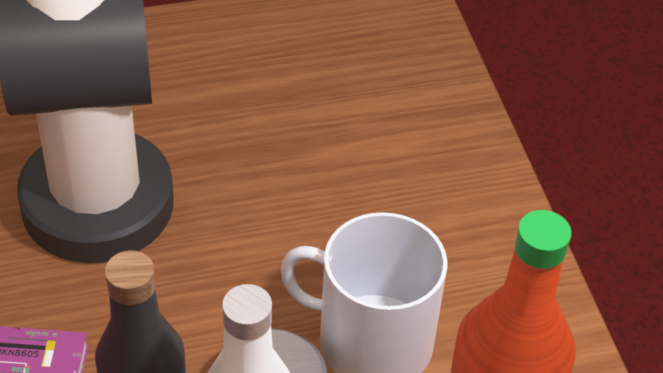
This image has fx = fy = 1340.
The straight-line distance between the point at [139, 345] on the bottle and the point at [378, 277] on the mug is 0.28 meters.
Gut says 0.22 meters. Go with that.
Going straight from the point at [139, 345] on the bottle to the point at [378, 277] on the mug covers 0.28 meters.
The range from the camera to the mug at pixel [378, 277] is 1.08 meters.
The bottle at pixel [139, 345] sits 0.86 meters from the camera.
